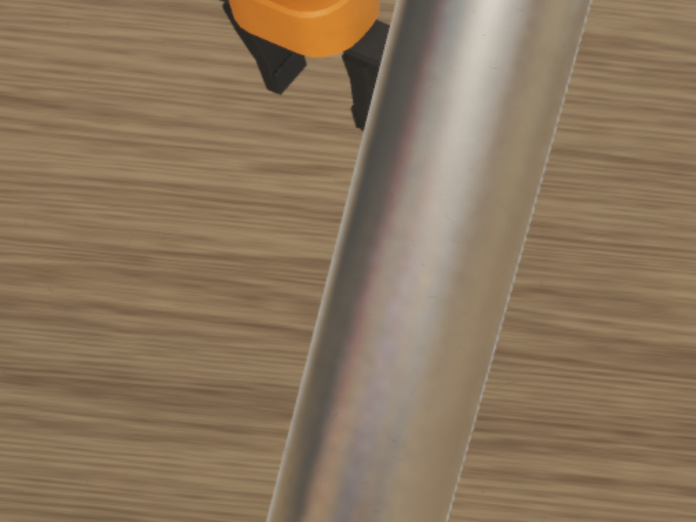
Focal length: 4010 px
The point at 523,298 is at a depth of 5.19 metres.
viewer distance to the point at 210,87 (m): 5.58
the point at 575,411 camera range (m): 4.98
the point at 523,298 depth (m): 5.19
